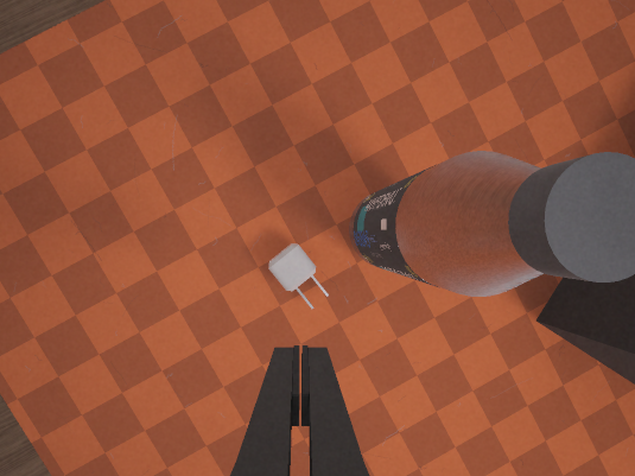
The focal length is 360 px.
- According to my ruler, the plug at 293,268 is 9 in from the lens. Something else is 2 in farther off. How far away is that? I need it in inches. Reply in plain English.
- That would be 11 in.
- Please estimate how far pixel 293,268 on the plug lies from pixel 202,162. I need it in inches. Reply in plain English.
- 4 in
